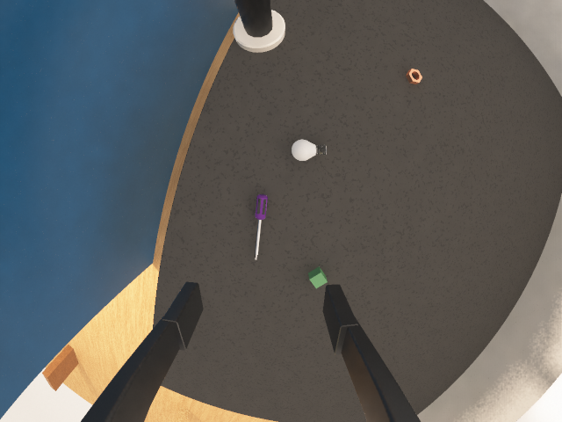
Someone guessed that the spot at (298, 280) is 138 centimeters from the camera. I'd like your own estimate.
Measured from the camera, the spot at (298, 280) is 43 centimeters away.
